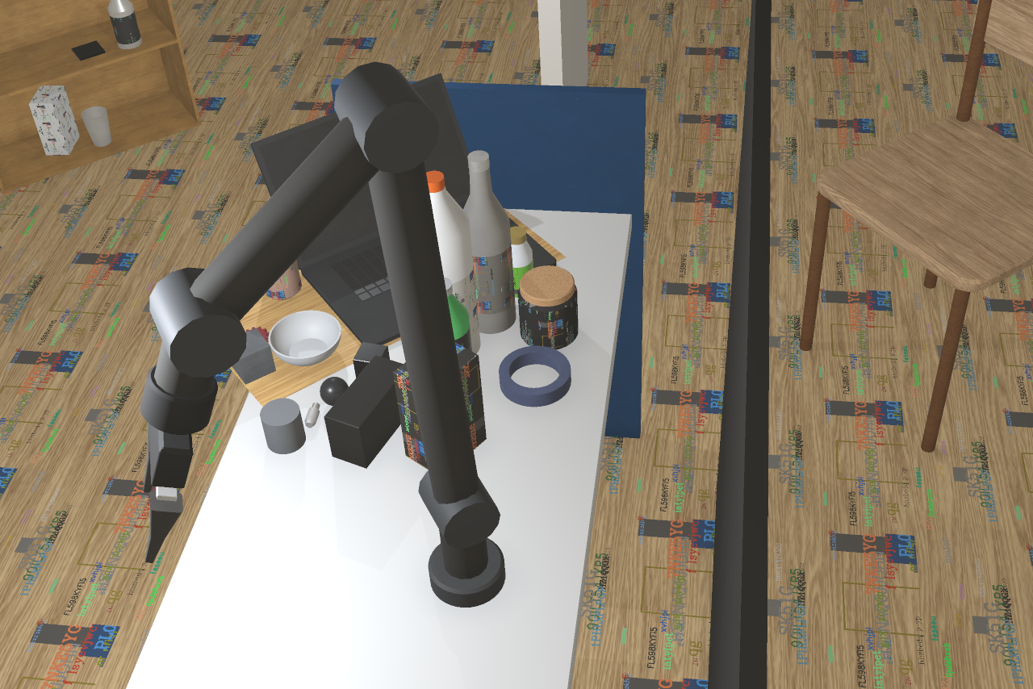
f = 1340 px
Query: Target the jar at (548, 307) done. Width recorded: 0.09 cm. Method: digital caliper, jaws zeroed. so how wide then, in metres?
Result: 0.09 cm can't be right. It looks like about 0.09 m.
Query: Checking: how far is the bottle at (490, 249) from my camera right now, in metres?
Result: ~1.96 m
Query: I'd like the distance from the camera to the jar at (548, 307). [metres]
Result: ~1.97 m
